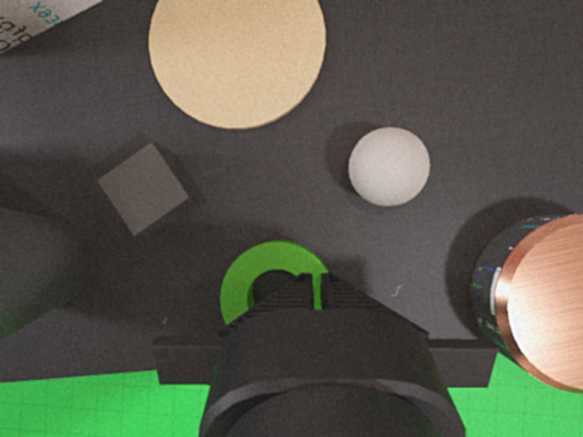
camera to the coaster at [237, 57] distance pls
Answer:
about 8.3 inches
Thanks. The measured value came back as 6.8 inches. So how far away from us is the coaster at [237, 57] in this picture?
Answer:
6.8 inches
